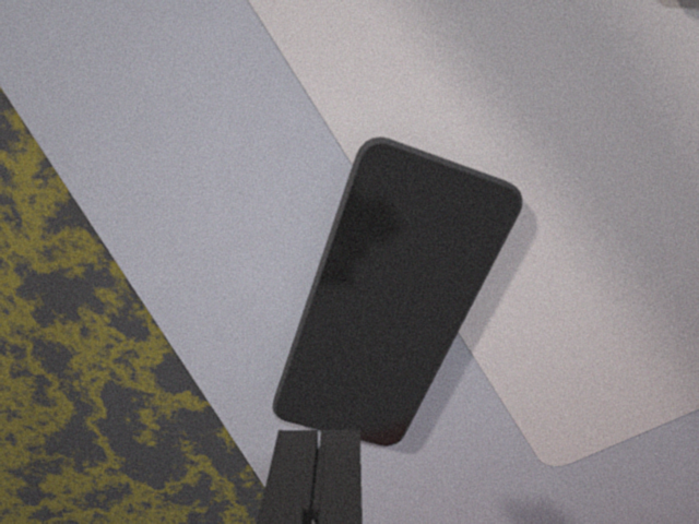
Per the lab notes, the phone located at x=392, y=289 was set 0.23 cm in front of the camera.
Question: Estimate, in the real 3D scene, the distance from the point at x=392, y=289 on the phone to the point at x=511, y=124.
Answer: Around 8.1 cm.

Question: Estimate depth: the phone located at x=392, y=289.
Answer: It looks closer to 17.1 cm, so I'd double-check that 0.23 cm.

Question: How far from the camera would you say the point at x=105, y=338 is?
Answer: 90.3 cm, roughly.

